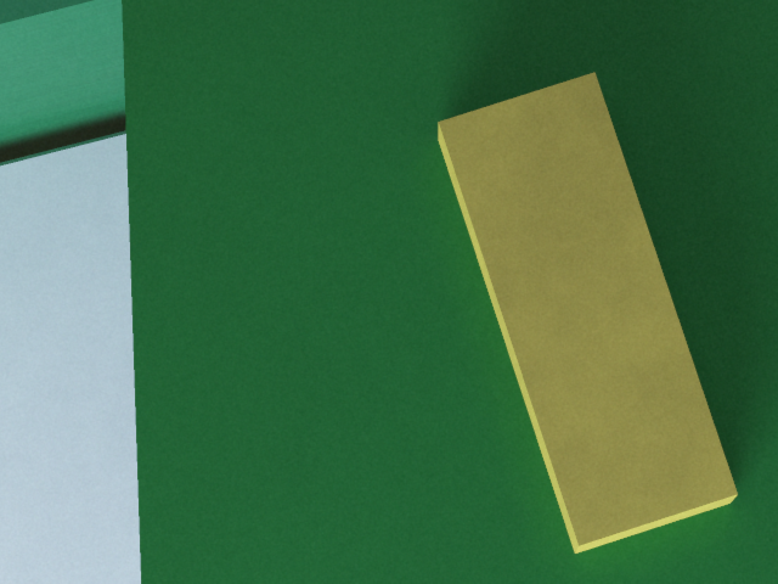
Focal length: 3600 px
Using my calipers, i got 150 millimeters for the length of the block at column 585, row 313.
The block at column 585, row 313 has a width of 56 millimeters.
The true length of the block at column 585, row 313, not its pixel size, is 150 millimeters.
